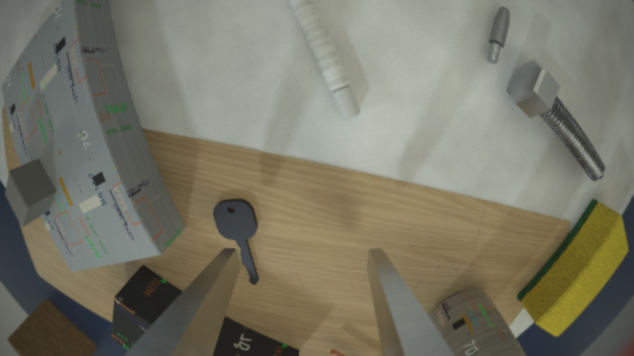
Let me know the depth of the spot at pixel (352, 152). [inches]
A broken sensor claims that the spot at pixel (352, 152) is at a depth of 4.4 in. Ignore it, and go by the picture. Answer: 5 in
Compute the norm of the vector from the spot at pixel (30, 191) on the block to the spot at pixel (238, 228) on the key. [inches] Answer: 5.1 in
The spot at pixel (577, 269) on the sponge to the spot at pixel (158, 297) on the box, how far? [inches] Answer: 11.6 in
